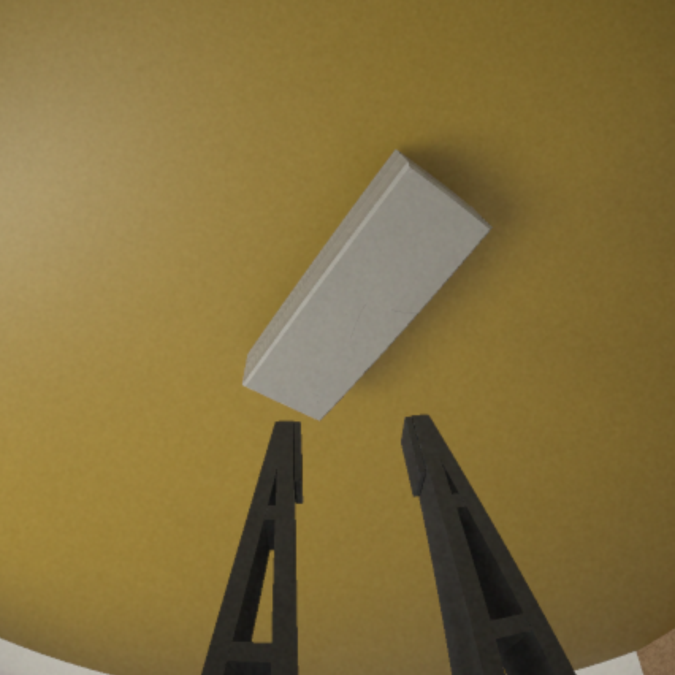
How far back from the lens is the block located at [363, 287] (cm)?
12.7 centimetres
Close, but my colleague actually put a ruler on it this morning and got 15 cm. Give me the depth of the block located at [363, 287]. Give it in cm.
15 centimetres
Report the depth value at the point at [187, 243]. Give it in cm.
16 centimetres
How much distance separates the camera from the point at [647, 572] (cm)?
43.7 centimetres
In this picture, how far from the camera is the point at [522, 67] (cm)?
12.7 centimetres
